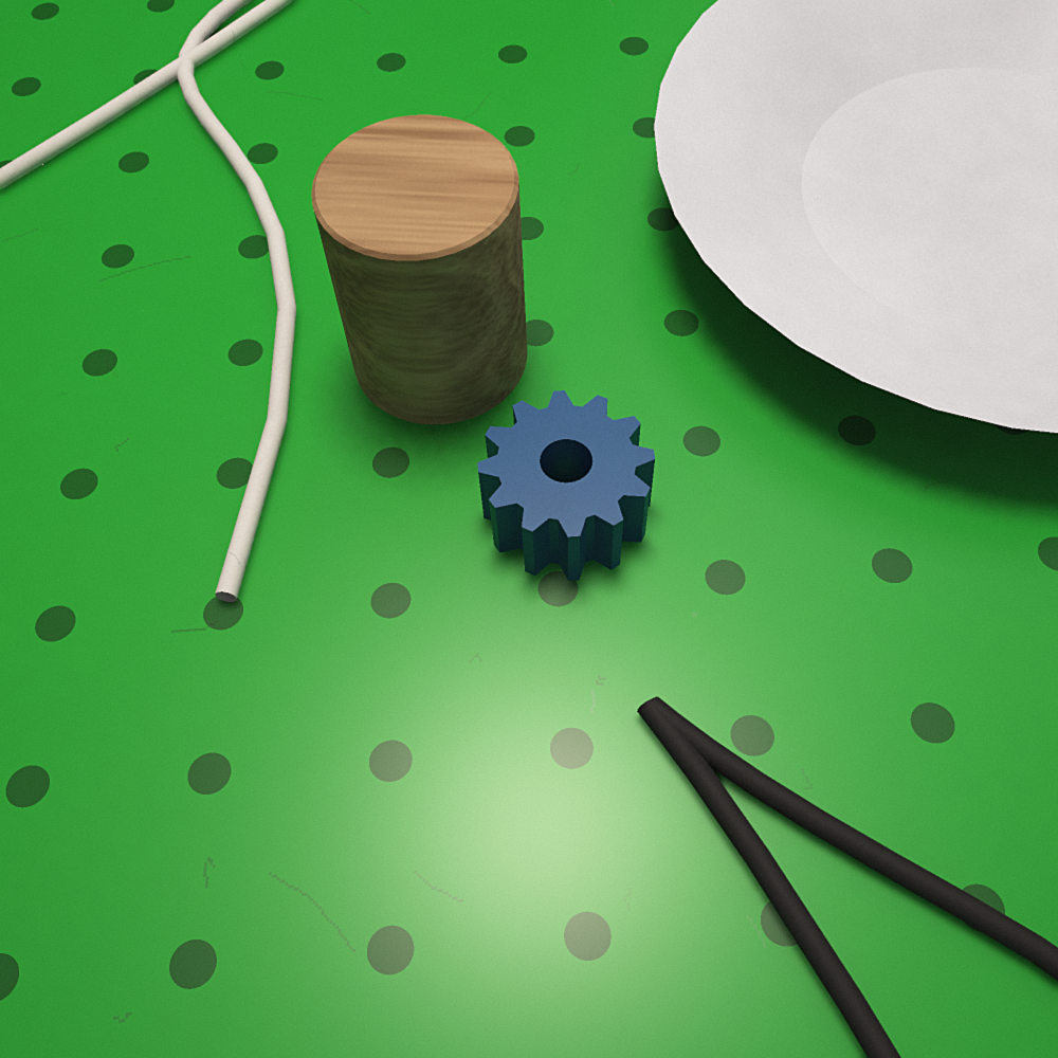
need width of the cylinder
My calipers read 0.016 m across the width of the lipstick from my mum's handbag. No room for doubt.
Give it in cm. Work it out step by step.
Distance from the camera ≈ 22.5 cm
Edge pixels: (334, 292), (522, 245)
Span in pixels = √((522 − 334)² + (292 − 245)²) = 194 px
Focal length ≈ 1150 px
Actual span = distance from the camera × span in pixels ÷ focal length = 22.5 × 194 ÷ 1150 = 3.8 cm
